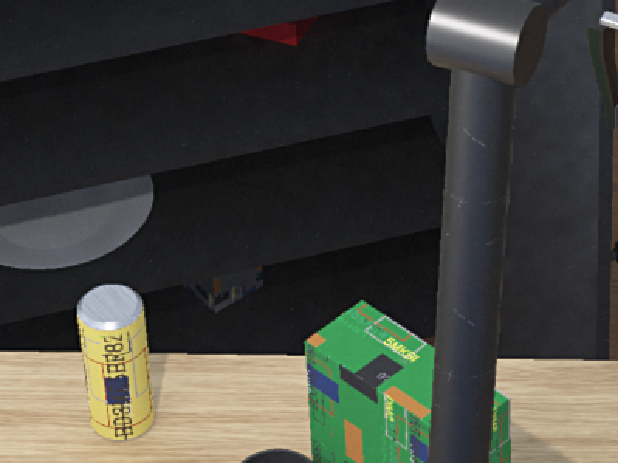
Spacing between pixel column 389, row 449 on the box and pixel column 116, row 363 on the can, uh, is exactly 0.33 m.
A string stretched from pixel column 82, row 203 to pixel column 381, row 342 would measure 1.49 m.
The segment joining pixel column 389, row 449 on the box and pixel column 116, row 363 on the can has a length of 0.33 m.
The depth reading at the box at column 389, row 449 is 2.91 m.
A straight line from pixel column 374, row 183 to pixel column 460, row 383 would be 1.91 m long.
